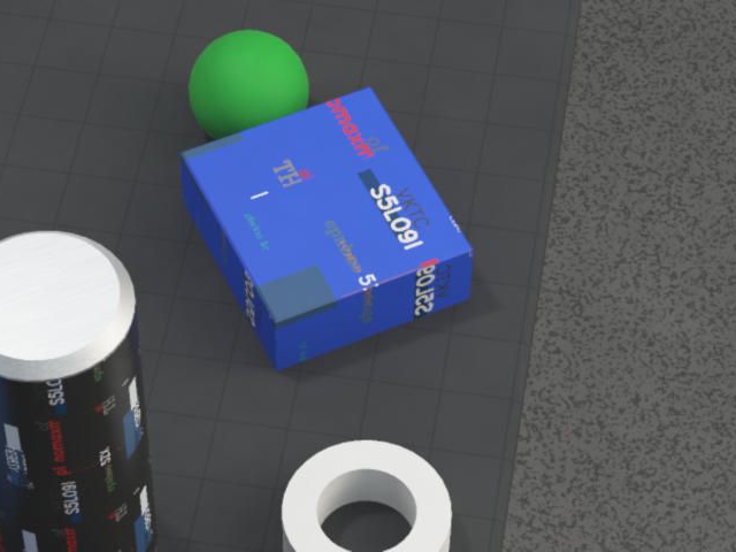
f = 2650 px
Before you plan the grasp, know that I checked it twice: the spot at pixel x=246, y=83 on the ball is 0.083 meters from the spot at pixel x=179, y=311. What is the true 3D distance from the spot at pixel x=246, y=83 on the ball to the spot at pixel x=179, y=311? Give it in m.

0.083

